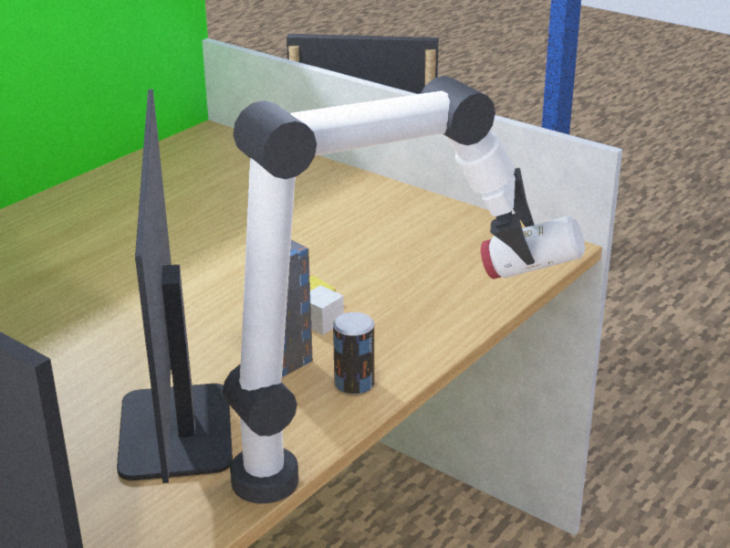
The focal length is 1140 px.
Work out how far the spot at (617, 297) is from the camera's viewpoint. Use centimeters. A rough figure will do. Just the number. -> 357
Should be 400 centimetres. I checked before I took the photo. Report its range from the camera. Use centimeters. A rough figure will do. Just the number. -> 400
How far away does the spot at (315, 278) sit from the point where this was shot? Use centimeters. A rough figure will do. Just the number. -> 238
